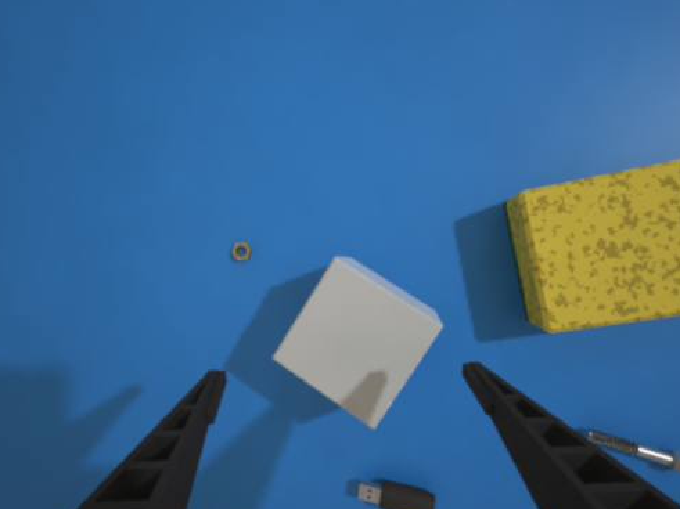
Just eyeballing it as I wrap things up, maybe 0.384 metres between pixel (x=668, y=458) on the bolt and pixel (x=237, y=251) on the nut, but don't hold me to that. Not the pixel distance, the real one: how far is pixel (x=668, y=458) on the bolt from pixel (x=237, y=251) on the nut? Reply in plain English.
Straight-line distance, pixel (x=668, y=458) on the bolt to pixel (x=237, y=251) on the nut: 0.24 metres.
